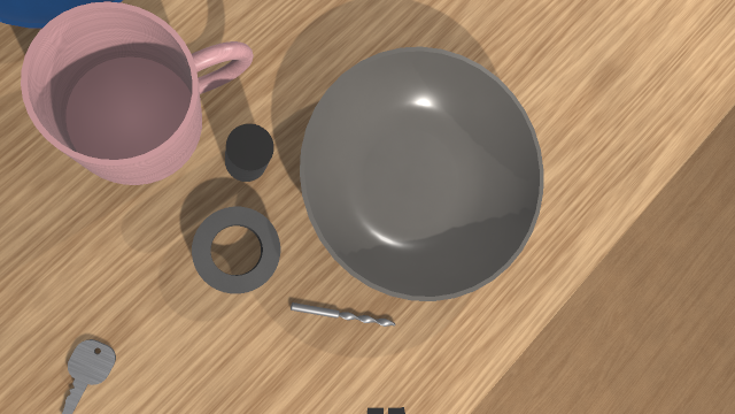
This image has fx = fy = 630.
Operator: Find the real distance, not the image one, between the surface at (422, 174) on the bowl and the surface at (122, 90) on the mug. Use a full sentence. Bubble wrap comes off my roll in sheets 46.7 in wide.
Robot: The 3D distance between the surface at (422, 174) on the bowl and the surface at (122, 90) on the mug comes to 8 in.
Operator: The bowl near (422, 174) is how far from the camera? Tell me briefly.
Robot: The scene depth at the bowl near (422, 174) is 17.4 in.
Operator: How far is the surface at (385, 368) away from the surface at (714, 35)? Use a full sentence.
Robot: In the real scene, the surface at (385, 368) and the surface at (714, 35) are separated by 14.8 in, point to point.
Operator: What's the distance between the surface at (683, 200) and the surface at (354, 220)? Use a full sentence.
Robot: The straight-line distance between the surface at (683, 200) and the surface at (354, 220) is 46.6 in.
